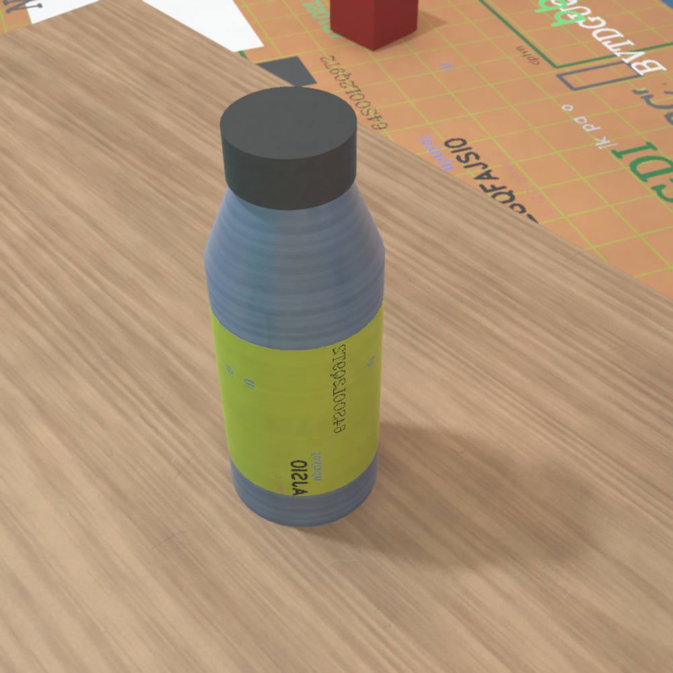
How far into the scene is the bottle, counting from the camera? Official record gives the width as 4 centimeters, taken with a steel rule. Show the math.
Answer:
Actual span ~ 4.0 cm (given)
Endpoints: (209, 306), (383, 306)
Span in pixels = 383 - 209 = 174 px
Focal length ~ 970 px
Distance = focal length * actual span / span in pixels = 970 * 4.0 / 174 = 22.3 cm
